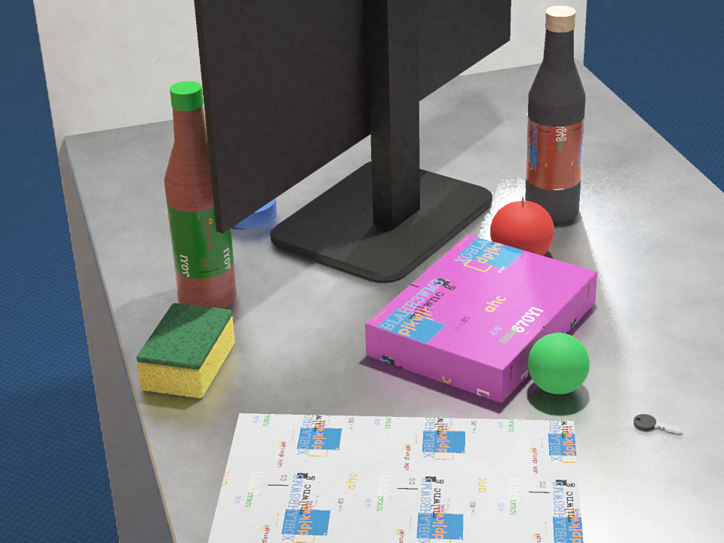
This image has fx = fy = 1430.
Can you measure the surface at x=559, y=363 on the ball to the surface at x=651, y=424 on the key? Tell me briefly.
Close to 0.1m.
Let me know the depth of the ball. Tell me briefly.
Approximately 1.26m.
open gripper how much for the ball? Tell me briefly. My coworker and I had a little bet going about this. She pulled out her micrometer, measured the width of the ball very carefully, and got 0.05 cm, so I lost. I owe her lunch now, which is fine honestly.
About 0.05m, going by the photo. Is 0.05 cm a typo?
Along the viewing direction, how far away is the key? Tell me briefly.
Maybe 1.24m.
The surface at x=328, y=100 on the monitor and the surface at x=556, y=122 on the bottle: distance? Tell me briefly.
It comes to 0.25m.
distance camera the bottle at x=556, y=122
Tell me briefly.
Around 1.49m.
